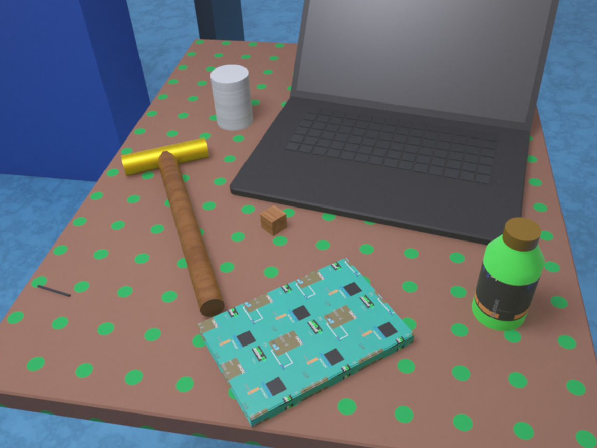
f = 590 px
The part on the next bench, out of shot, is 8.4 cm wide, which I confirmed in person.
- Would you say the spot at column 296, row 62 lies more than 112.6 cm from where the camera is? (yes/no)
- no
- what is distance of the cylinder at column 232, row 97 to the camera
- 80.3 cm
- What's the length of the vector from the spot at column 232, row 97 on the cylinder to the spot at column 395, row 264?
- 33.9 cm
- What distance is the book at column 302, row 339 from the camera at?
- 54.7 cm
